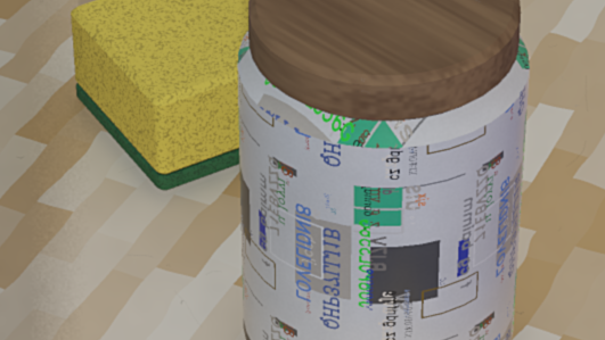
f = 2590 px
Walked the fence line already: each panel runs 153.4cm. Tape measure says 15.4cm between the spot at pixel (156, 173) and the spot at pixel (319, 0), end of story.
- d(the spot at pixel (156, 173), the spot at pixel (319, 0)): 15.4cm
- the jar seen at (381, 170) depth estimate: 72.2cm
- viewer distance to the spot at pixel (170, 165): 86.8cm
